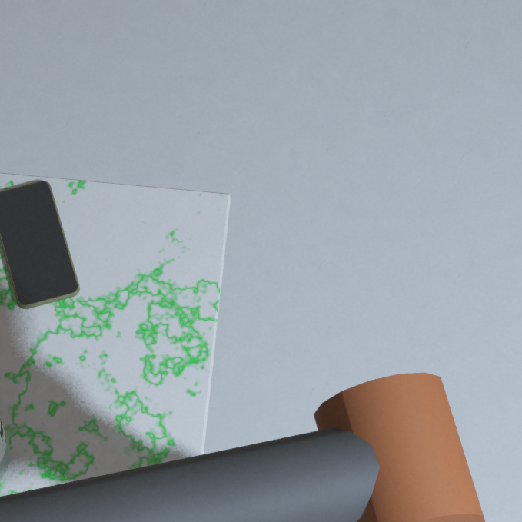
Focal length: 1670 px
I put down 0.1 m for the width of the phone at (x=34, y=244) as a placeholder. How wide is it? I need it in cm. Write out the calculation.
Depth ≈ 178.8 cm
Edge pixels: (4, 252), (65, 236)
Apparent size = √((65 - 4)² + (252 - 236)²) = 63 px
Actual size = depth × apparent size / focal length = 178.8 × 63 / 1670 = 6.7 cm
